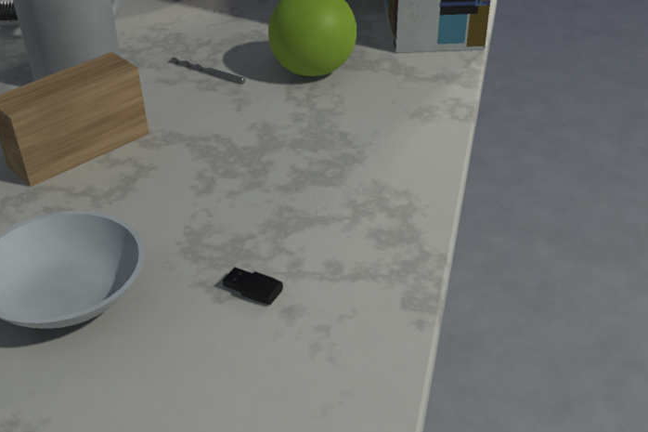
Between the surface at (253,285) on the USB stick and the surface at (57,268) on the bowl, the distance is 0.109m.
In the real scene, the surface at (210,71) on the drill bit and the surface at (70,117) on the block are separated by 0.139m, point to point.
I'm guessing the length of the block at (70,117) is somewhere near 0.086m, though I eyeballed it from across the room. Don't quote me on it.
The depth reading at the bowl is 0.453m.
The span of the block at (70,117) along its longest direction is 0.093m.
